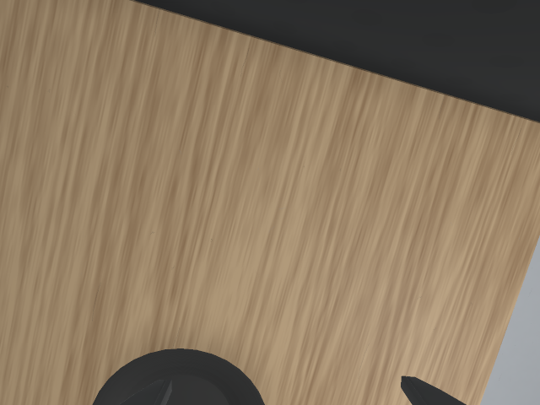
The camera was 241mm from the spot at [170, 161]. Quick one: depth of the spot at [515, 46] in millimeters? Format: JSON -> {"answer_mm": 171}
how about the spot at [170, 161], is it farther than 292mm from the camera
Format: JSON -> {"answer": false}
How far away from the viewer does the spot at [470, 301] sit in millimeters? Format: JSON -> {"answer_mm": 267}
